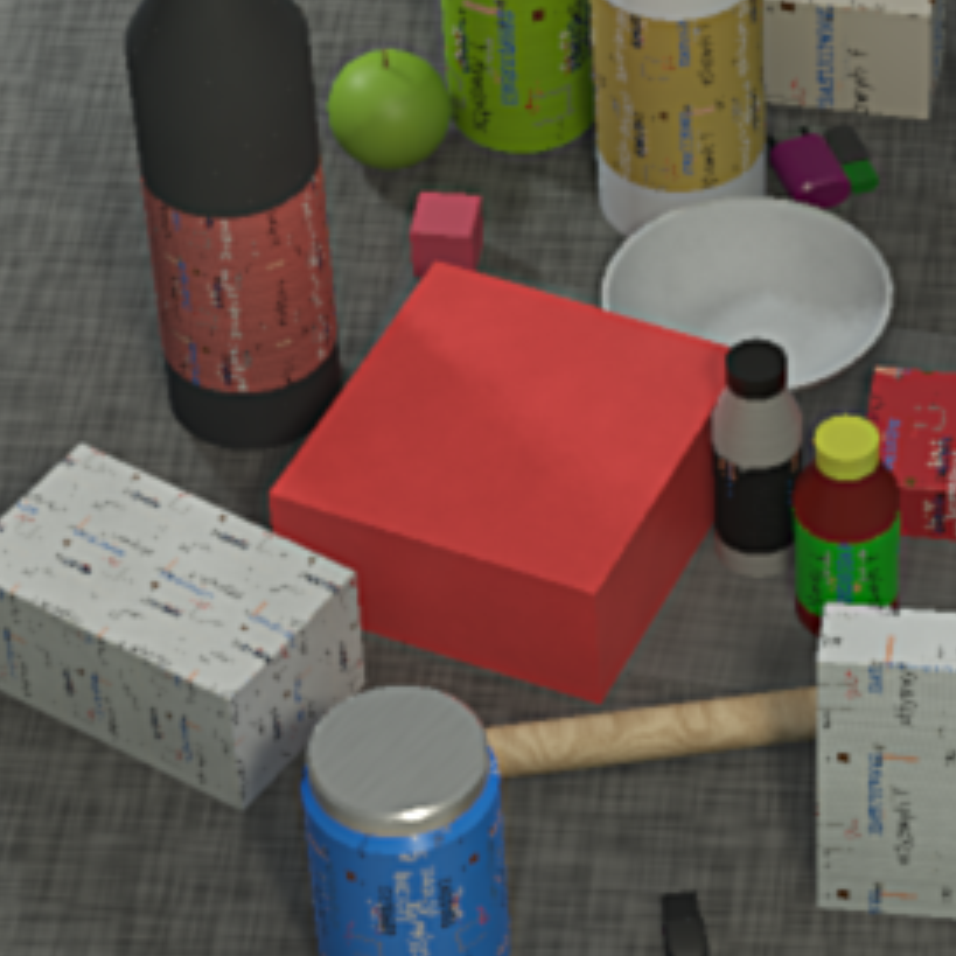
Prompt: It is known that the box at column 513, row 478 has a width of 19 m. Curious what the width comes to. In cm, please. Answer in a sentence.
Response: Roughly 19 cm. The 19 m figure must have the wrong number or unit.

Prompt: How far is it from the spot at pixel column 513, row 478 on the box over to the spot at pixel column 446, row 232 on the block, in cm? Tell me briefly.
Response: Estimated: 24 cm.

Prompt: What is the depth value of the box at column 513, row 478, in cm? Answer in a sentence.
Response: It's 240 cm away.

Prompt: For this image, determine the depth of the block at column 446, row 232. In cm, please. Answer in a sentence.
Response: I'd estimate 259 cm.

